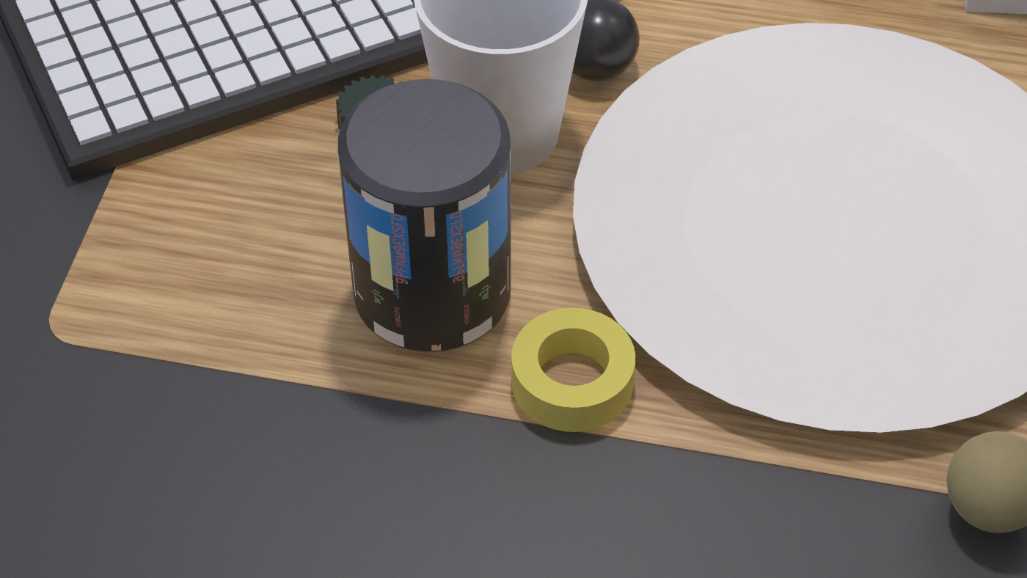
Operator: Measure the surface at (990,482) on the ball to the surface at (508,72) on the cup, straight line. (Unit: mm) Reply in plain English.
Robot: Looks like 282 mm.
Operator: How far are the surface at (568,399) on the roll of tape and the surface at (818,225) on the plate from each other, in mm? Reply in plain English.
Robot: Roughly 168 mm in a straight line.
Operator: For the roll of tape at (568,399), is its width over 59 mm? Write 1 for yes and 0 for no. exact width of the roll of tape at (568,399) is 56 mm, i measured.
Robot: 0
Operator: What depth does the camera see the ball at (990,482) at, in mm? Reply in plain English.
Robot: The depth is 815 mm.
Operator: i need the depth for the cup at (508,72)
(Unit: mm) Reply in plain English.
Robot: It's 904 mm away.
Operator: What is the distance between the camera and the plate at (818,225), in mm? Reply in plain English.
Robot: The depth is 950 mm.
